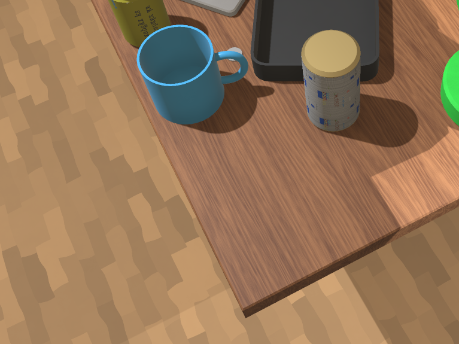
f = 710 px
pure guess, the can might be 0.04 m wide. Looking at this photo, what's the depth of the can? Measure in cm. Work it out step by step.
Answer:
Actual size ≈ 6.3 cm
Opposite edges: (304, 80), (359, 80)
Size in pixels = 359 − 304 = 55 px
Distance = focal length × actual size / size in pixels = 710 × 6.3 / 55 = 81.3 cm
